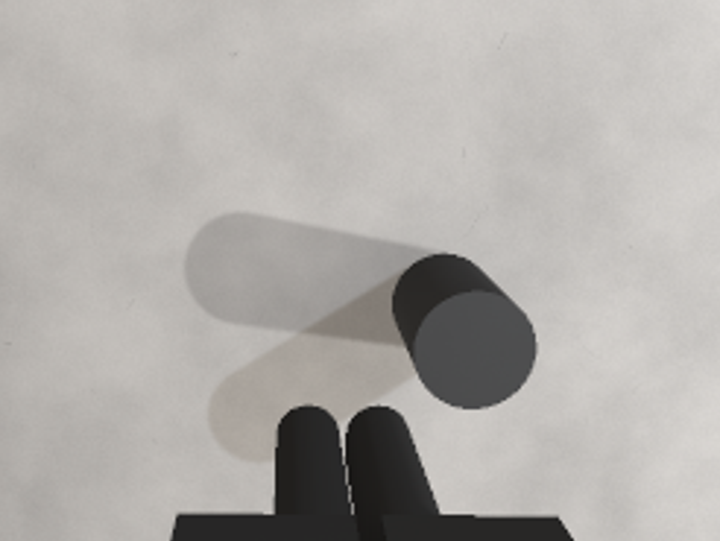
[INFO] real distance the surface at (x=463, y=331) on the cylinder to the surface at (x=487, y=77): 9 centimetres.
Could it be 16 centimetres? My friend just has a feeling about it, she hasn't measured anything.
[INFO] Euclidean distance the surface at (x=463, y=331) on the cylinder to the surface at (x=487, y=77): 9 centimetres.
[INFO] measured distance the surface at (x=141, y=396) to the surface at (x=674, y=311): 18 centimetres.
